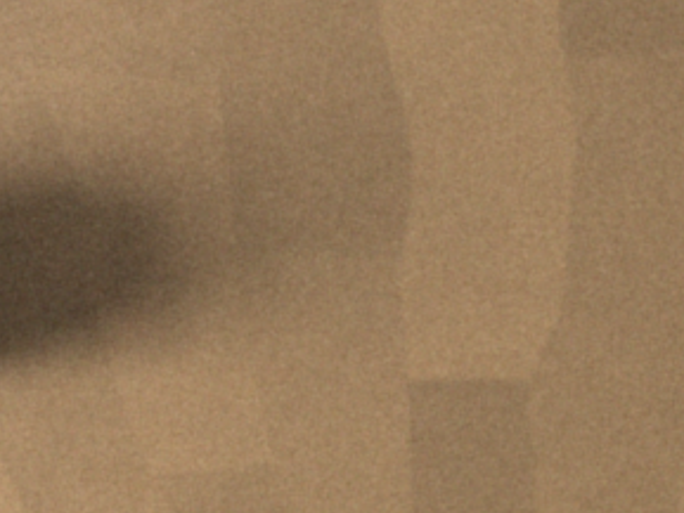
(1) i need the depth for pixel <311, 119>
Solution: about 20.2 centimetres
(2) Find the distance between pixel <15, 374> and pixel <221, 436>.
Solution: about 5.1 centimetres
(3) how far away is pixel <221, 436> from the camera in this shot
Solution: about 26.2 centimetres
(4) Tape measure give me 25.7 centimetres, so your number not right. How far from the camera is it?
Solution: 25.7 centimetres
